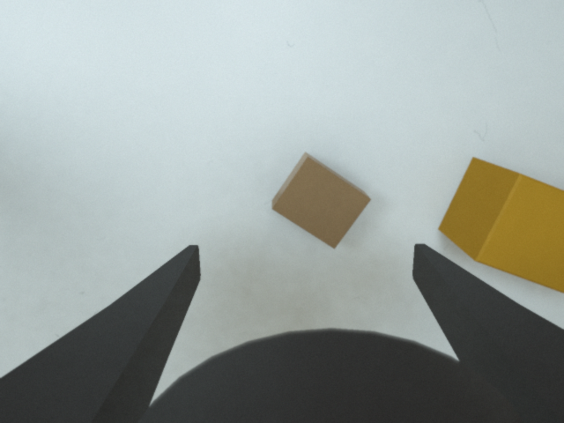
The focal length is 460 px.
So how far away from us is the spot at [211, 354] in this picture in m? 0.344 meters
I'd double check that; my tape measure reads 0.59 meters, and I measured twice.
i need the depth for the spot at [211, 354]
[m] 0.59 meters
